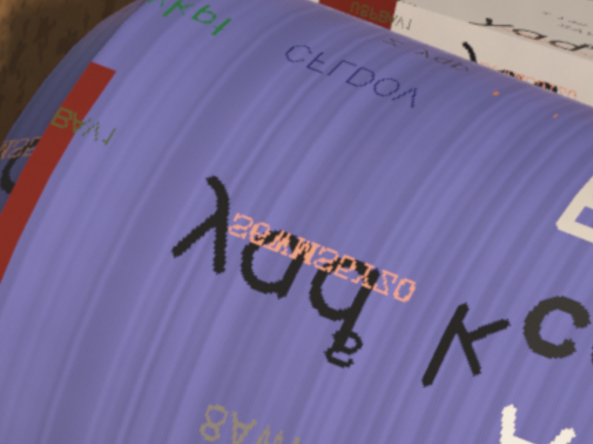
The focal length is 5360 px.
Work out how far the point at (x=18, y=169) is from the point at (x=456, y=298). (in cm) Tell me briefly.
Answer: That's roughly 5.1 centimetres.
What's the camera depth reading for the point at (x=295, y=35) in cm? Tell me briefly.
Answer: 59.6 centimetres from the camera.
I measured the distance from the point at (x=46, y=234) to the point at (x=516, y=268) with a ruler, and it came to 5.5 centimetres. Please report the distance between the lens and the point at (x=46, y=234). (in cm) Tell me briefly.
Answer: The camera is 62 centimetres from the point at (x=46, y=234).
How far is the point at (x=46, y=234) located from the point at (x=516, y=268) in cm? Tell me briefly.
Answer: The stated value is 5.5 centimetres.
